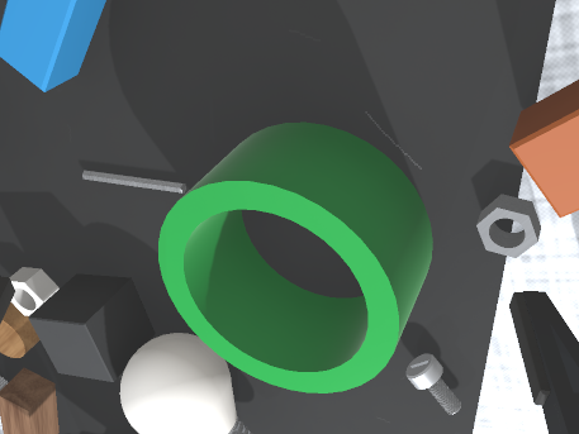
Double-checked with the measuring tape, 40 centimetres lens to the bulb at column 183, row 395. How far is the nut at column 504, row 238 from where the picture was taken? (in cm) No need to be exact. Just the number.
31
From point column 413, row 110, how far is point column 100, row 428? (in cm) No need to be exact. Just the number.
43
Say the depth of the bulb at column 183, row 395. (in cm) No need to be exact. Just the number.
40
